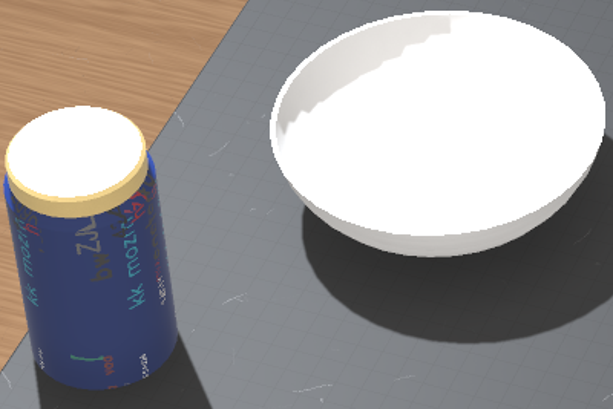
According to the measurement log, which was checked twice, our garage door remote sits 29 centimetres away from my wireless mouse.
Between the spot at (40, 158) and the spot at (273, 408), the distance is 19 centimetres.
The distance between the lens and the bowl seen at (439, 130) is 226 centimetres.
